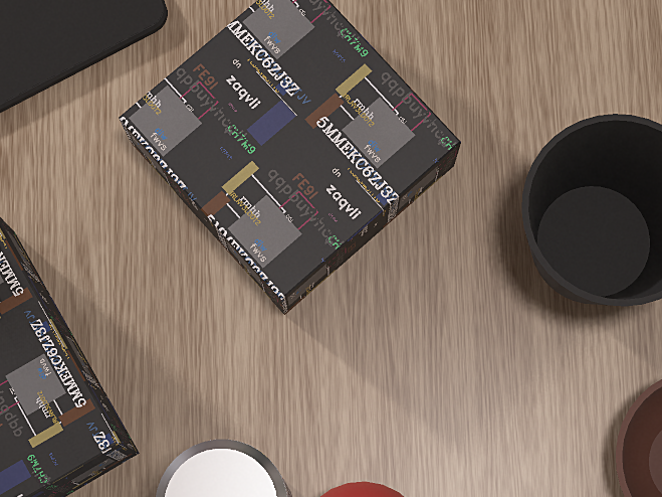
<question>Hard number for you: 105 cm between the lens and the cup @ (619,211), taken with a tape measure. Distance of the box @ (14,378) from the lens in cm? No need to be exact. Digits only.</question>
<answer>94</answer>
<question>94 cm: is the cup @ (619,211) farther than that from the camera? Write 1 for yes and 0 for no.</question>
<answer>1</answer>
